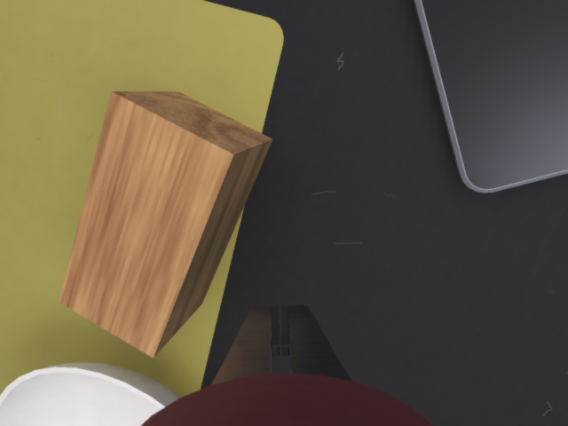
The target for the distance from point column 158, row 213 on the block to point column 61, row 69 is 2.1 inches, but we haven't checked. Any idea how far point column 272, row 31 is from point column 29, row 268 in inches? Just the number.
8.1
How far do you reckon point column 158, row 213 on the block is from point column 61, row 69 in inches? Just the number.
4.3
